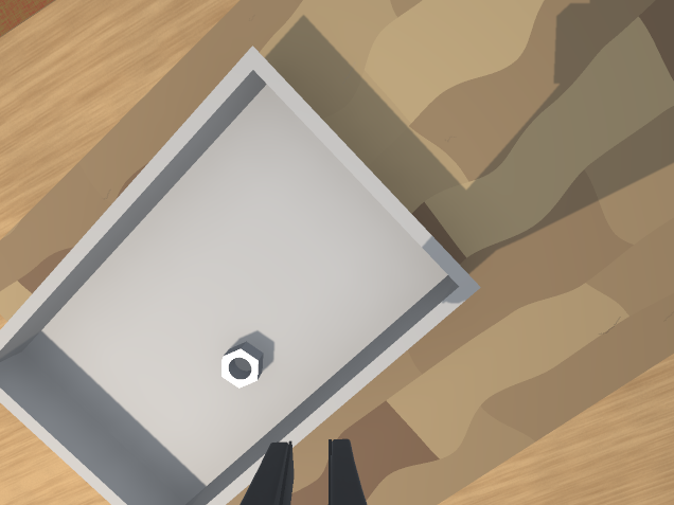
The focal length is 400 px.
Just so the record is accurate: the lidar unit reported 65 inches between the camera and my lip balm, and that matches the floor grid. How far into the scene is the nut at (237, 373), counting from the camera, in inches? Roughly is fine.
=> About 9 inches.
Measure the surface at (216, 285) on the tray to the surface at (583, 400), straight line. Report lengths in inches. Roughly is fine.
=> About 8 inches.
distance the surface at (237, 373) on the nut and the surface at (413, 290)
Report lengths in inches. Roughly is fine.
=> About 4 inches.
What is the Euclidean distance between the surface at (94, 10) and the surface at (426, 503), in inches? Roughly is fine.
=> About 12 inches.
